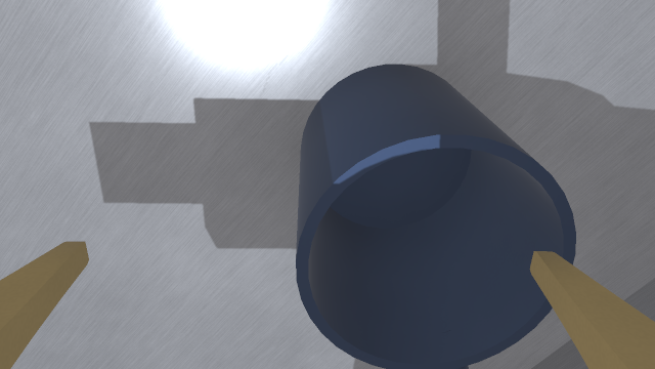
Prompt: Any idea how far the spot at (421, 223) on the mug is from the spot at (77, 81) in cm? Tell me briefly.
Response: The distance is about 13.7cm.

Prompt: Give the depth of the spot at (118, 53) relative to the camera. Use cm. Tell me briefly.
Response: Maybe 17cm.

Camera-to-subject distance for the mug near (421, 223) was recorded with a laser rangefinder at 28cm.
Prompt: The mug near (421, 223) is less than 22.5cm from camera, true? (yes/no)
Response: no

